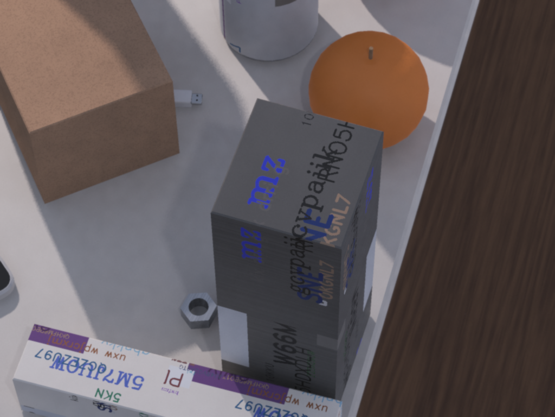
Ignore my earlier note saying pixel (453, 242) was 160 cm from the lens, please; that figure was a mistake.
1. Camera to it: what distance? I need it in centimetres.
Around 210.9 centimetres.
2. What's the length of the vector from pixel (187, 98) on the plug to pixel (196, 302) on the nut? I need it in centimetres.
Around 15.1 centimetres.
